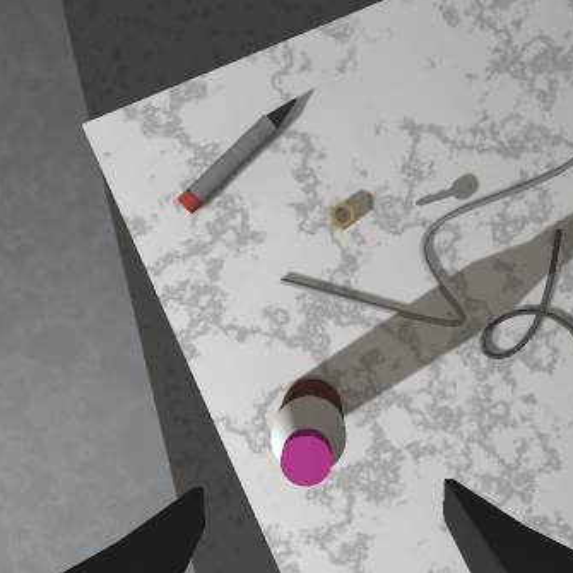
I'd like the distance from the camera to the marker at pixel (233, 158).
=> Approx. 33.1 centimeters.
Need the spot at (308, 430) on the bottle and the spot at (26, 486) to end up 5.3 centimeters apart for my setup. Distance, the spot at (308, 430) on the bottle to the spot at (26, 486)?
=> Approx. 126.9 centimeters.
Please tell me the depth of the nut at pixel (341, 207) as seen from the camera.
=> Approx. 32.9 centimeters.
